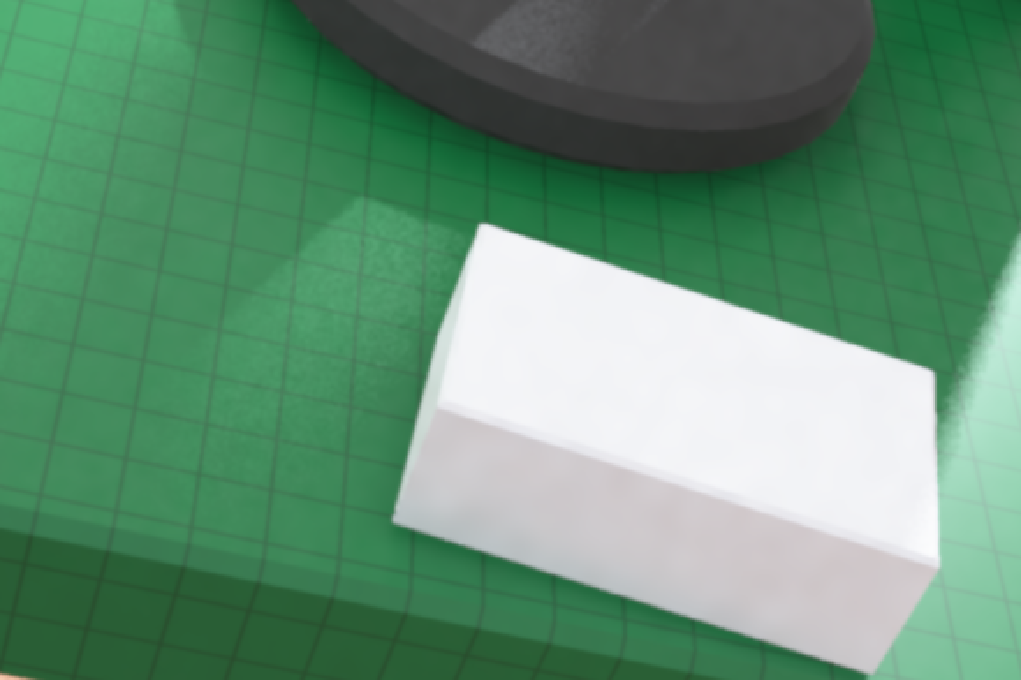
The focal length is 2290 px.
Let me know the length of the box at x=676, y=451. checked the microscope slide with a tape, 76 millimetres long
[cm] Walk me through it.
Depth ≈ 27.9 cm
Edges: (430, 371), (937, 532)
Size in the image = sqrt((937 - 430)^2 + (532 - 371)^2) = 532 px
Physical size = depth * size in the image / focal length = 27.9 * 532 / 2290 = 6.5 cm
